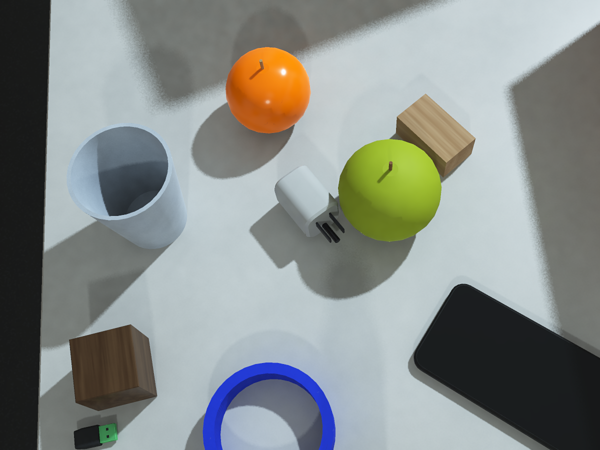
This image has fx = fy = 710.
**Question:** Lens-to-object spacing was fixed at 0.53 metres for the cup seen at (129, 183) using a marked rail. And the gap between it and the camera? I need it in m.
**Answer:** 0.53 metres from the camera.

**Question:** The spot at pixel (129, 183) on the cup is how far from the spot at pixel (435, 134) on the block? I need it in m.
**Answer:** 0.23 metres

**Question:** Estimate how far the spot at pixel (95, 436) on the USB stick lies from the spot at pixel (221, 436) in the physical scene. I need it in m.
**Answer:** I get 0.085 metres.

